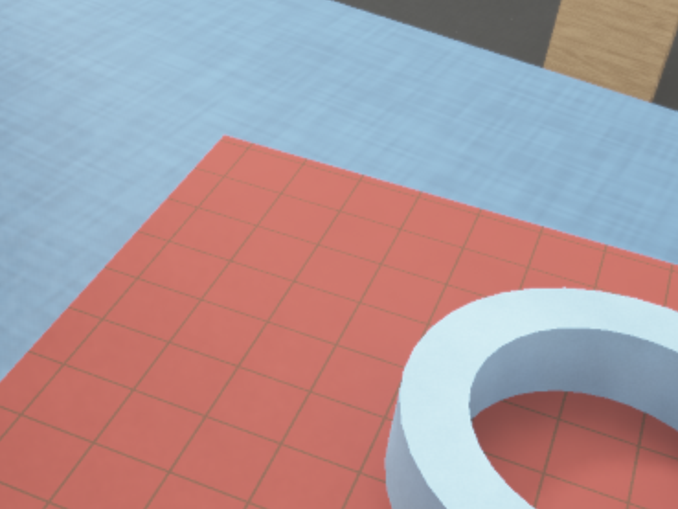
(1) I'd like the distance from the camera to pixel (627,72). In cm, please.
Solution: 203
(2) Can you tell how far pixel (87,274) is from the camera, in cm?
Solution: 32.7
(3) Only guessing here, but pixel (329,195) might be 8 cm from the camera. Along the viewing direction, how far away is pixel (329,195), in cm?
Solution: 37.8
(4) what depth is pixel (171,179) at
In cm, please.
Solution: 37.5
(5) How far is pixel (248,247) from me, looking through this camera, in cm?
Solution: 34.8
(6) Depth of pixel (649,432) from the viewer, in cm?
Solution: 30.3
